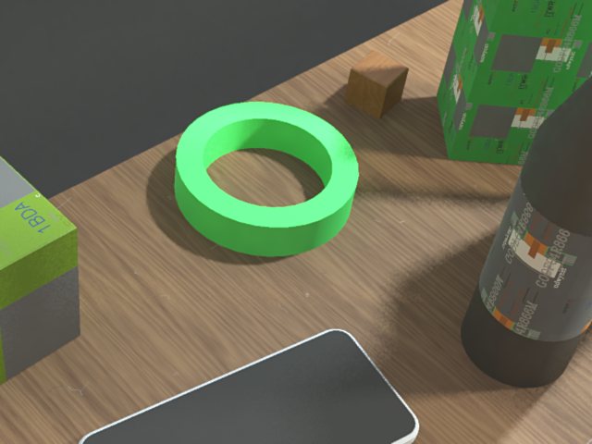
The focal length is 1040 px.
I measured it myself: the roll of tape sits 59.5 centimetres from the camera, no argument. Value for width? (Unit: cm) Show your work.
Distance = 59.5 cm (given)
Endpoints: (175, 179), (356, 179)
Span in pixels = 356 - 175 = 181 px
True span = distance * span in pixels / focal length = 59.5 * 181 / 1040 = 10.4 cm
